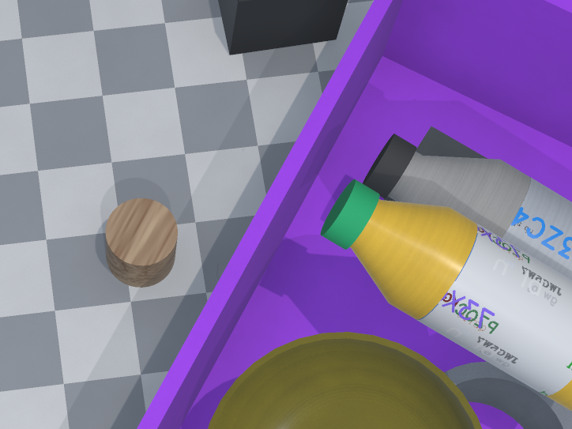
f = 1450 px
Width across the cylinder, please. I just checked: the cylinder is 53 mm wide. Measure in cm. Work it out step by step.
Real span = 5.3 cm, as given
No estimate is needed, so the answer is 5.3 cm.
